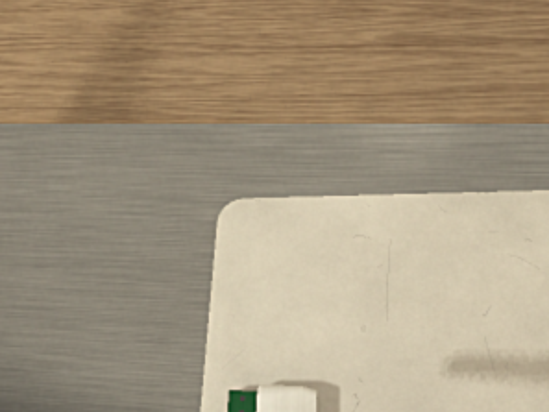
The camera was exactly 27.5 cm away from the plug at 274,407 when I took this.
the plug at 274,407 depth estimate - 27.5 cm.
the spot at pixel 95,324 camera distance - 32.5 cm.
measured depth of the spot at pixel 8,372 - 31.7 cm.
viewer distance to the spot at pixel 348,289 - 31.6 cm.
